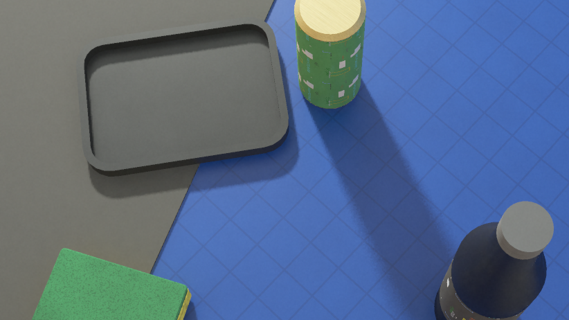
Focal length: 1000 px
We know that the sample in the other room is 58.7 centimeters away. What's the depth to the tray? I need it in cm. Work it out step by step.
Physical span: about 17.0 cm
Edge pixels: (79, 111), (282, 80)
Apparent span = sqrt((282 - 79)^2 + (111 - 80)^2) = 205 px
Distance = focal length * physical span / apparent span = 1000 * 17.0 / 205 = 82.9 cm
